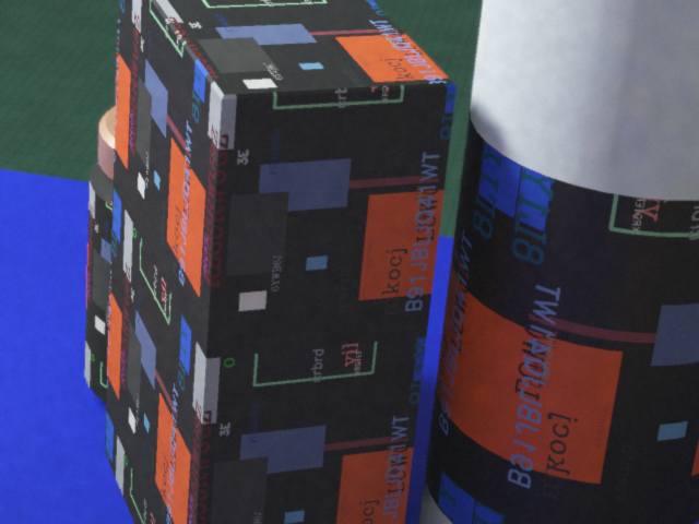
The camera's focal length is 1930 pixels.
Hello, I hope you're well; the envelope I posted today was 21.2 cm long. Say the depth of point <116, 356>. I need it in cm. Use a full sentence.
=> The range from the camera to point <116, 356> is 60.5 cm.
